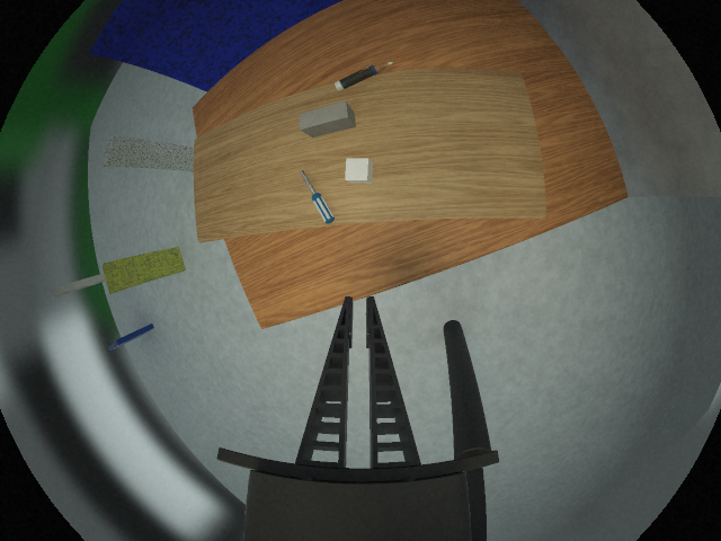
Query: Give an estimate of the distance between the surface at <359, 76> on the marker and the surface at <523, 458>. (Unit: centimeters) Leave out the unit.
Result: 224.4
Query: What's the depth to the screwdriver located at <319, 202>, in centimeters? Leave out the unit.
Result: 35.1
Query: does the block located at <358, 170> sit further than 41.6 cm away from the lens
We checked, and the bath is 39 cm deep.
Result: no
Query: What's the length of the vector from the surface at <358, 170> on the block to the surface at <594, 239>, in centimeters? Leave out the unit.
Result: 123.8
